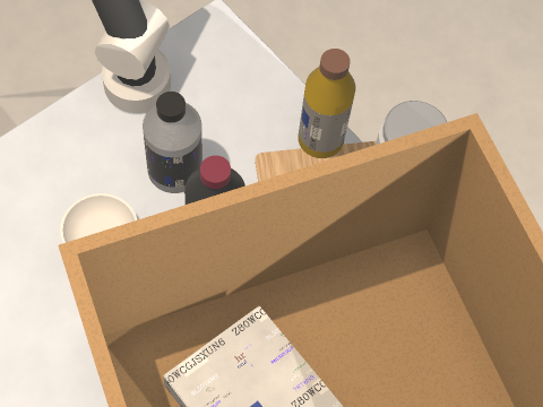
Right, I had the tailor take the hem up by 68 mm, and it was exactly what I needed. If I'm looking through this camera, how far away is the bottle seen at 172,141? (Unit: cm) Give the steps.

Actual size ≈ 6.0 cm
Opposite edges: (144, 142), (201, 142)
Size in pixels = 201 − 144 = 57 px
Focal length ≈ 1050 px
Depth = focal length × actual size ÷ size in pixels = 1050 × 6.0 ÷ 57 = 110.5 cm
